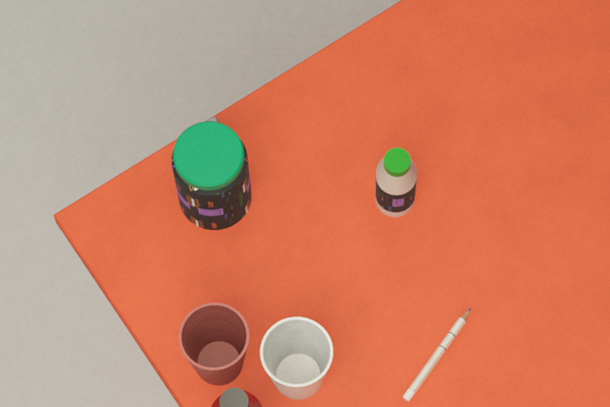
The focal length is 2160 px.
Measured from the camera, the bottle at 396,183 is 2.4m away.
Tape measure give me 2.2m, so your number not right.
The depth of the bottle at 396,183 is 2.2m.
